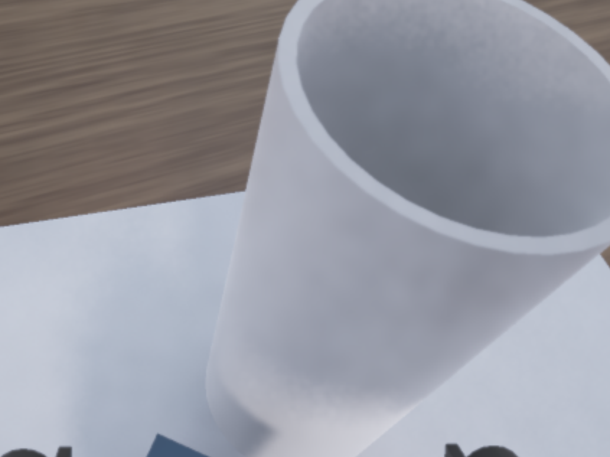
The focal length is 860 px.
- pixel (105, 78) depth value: 0.28 metres
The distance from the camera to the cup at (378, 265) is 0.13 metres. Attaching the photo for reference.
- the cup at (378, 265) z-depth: 0.13 metres
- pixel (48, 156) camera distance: 0.24 metres
